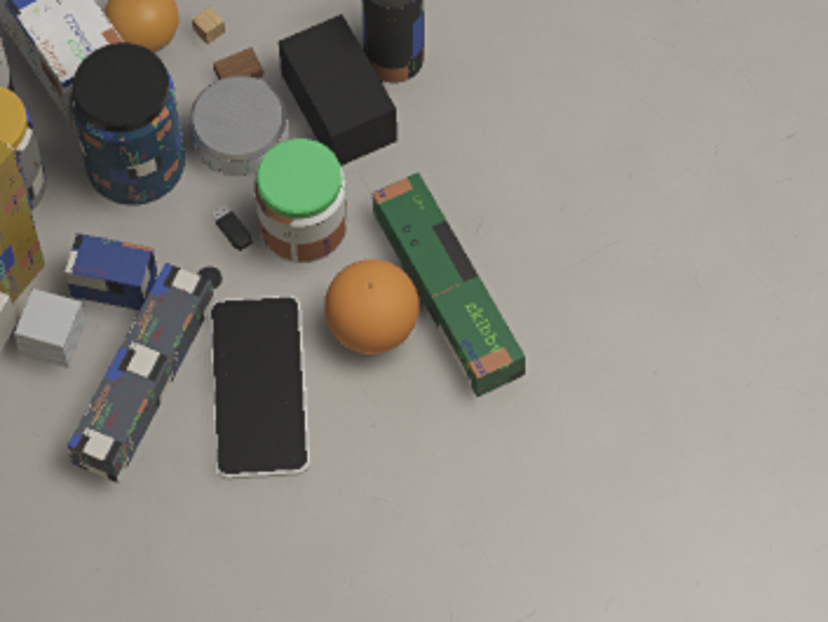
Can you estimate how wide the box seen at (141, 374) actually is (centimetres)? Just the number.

5

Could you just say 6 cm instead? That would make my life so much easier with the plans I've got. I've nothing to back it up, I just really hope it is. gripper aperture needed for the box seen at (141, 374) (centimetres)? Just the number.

5

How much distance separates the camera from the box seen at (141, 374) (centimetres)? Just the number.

231

